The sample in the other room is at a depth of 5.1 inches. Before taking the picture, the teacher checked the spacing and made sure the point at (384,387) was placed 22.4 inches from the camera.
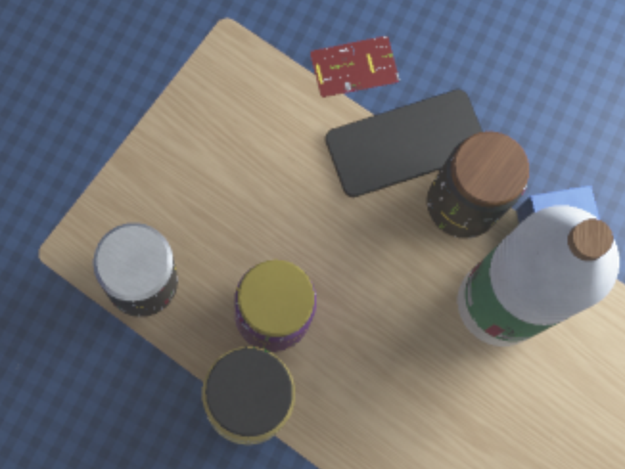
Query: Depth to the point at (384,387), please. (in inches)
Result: 22.4 inches from the camera.
